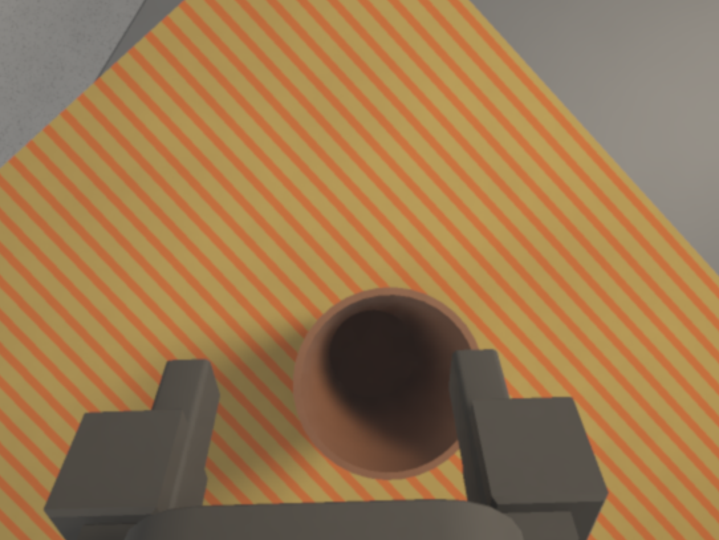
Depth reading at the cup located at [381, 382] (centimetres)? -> about 31.5 centimeters
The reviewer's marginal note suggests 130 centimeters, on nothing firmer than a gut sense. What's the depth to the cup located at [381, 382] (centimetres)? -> about 31.5 centimeters
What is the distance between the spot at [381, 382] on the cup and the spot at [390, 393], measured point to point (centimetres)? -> about 0.8 centimeters
